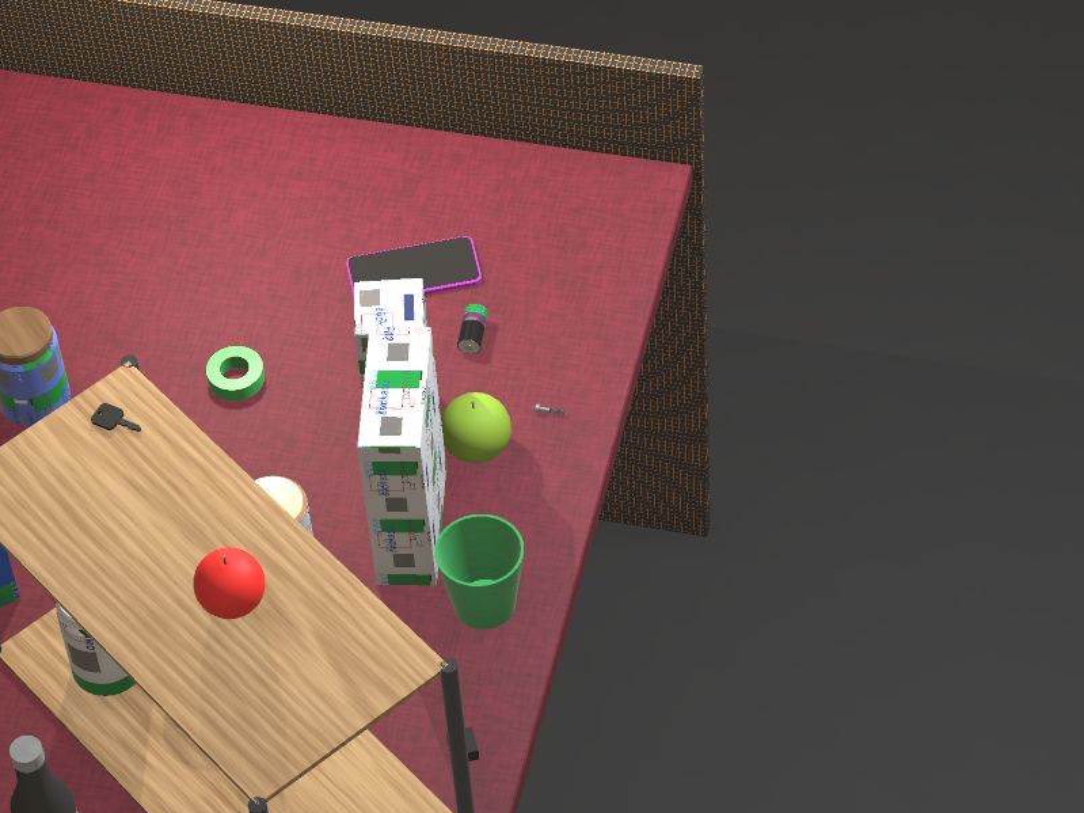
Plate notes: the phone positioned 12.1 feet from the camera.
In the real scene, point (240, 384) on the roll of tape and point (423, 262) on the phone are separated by 0.8 feet, point to point.
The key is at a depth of 10.7 feet.
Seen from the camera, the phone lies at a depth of 12.1 feet.
